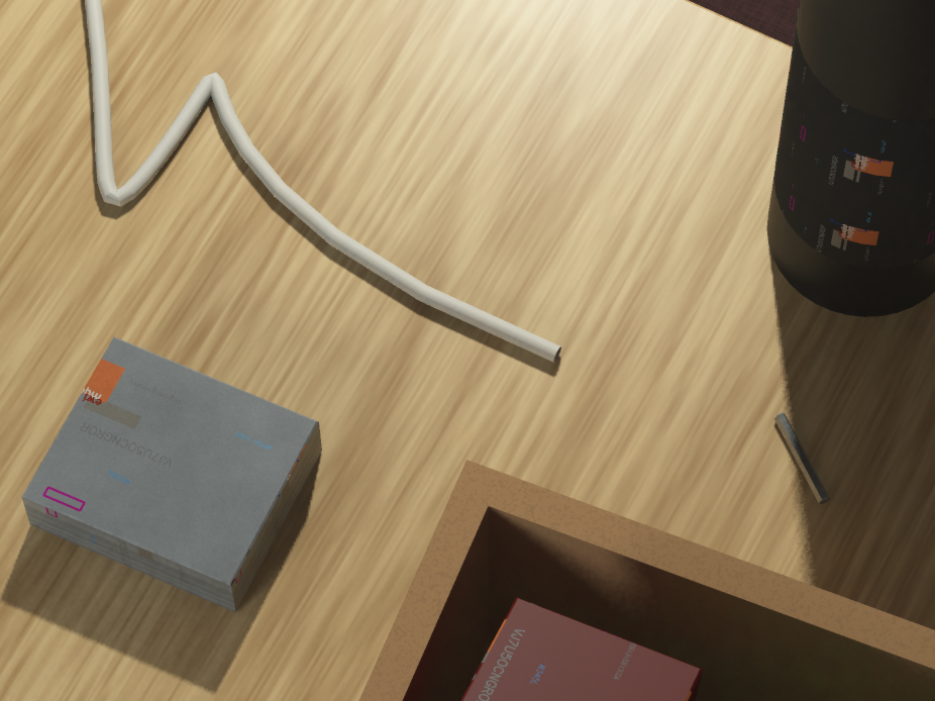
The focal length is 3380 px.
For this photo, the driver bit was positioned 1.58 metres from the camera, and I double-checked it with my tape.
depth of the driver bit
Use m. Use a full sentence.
Relative to the camera, the driver bit sits at a depth of 1.58 metres.

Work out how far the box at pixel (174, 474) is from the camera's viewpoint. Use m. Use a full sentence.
The distance from the camera to the box at pixel (174, 474) is 1.54 metres.

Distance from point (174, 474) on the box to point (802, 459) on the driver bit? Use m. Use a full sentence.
The 3D distance between point (802, 459) on the driver bit and point (174, 474) on the box comes to 0.29 metres.

